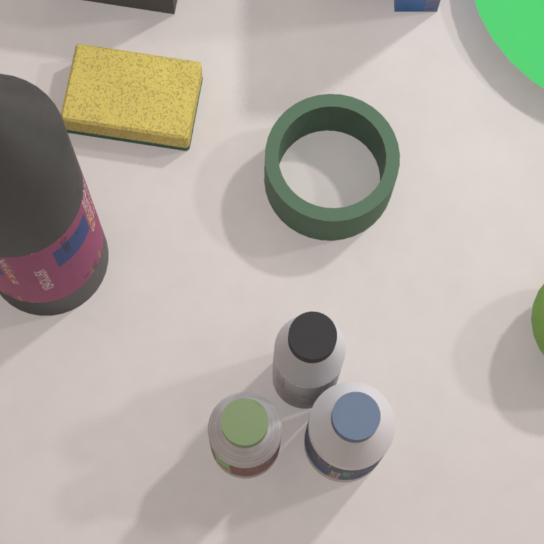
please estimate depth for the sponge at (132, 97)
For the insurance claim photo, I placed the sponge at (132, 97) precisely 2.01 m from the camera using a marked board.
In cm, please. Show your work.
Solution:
Distance from the camera ≈ 201.0 cm (from the question)
No estimate is needed, so the answer is 201.0 cm.
